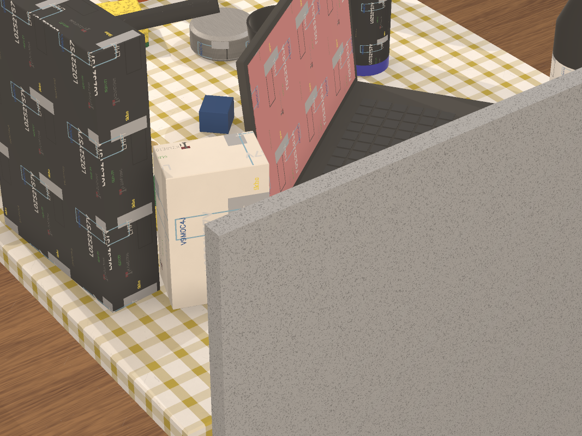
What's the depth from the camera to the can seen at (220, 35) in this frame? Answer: Maybe 1.93 m.
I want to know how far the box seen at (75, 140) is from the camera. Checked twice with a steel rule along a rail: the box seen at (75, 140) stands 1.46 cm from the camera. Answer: 1.46 cm can't be right. It looks like about 1.46 m.
